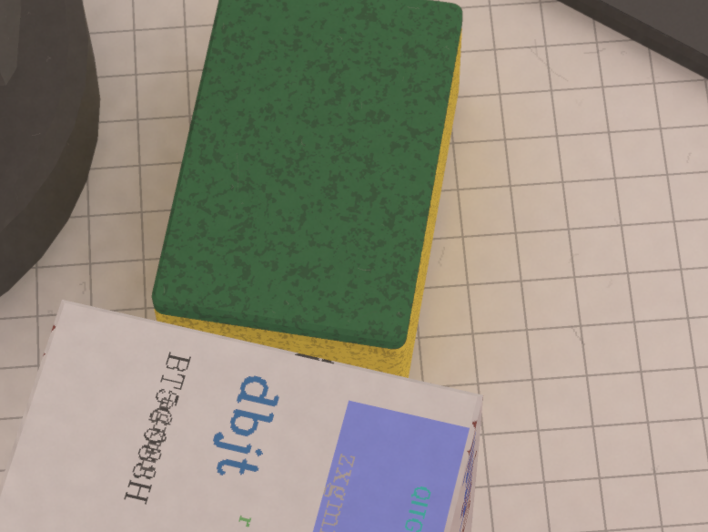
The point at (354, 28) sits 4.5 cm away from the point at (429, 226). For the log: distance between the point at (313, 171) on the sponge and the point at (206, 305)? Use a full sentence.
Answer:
In the real scene, the point at (313, 171) on the sponge and the point at (206, 305) are separated by 3.7 cm, point to point.
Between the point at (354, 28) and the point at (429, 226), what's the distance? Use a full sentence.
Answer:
The Euclidean distance from the point at (354, 28) to the point at (429, 226) measures 4.5 cm.
